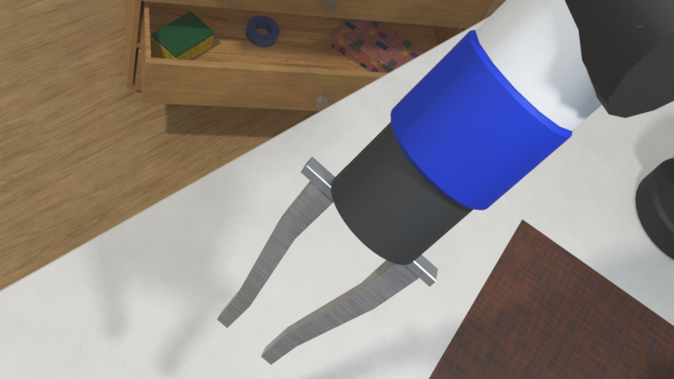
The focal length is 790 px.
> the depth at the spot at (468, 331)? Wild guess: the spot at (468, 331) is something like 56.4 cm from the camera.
68.8 cm
